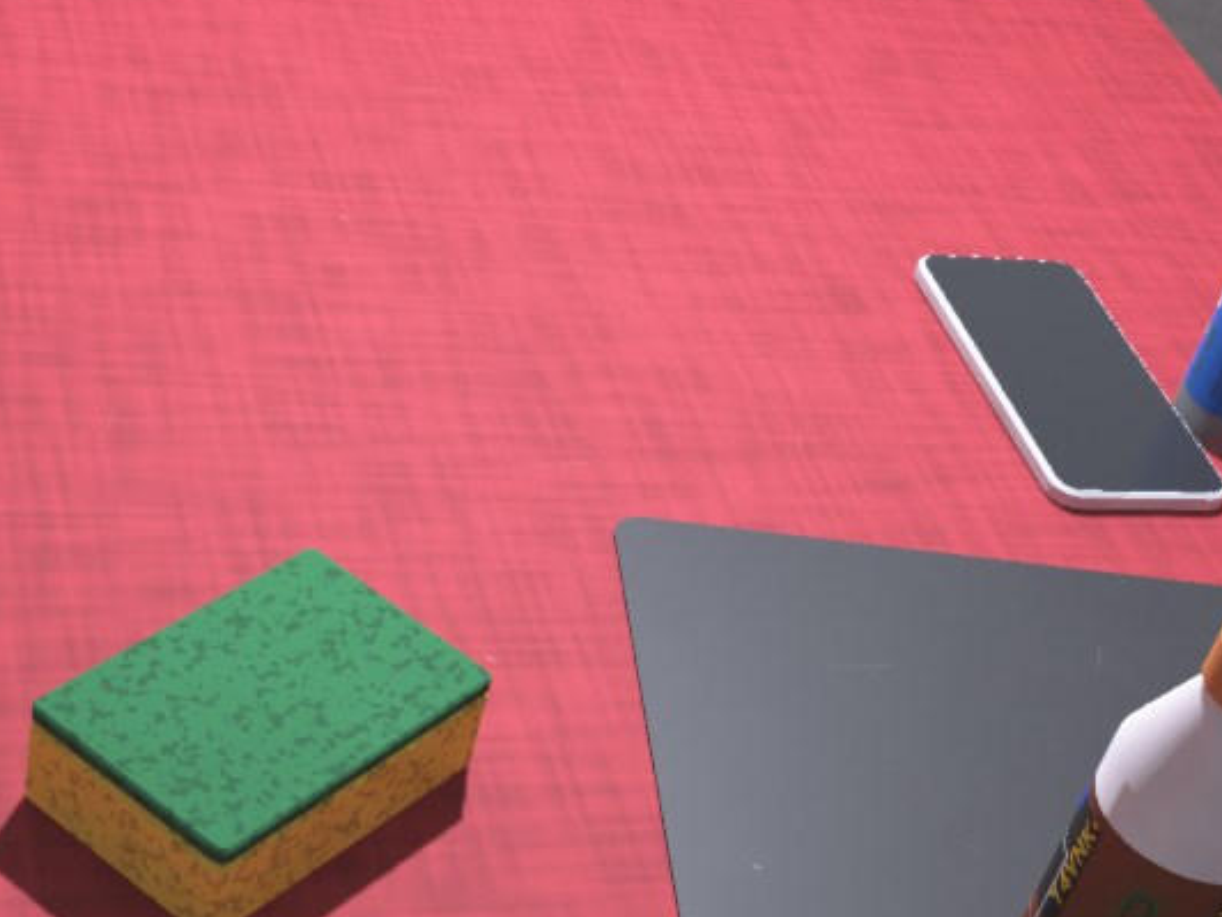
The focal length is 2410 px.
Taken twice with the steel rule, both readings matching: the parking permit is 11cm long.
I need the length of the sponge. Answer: Roughly 11.6cm.
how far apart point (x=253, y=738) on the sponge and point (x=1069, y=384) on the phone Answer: Roughly 41.5cm.
